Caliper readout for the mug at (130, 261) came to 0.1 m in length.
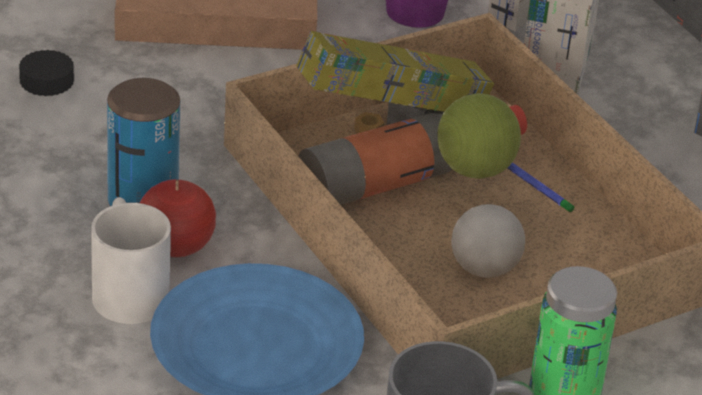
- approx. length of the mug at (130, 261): 0.1 m
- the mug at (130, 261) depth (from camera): 1.7 m
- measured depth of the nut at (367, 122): 2 m
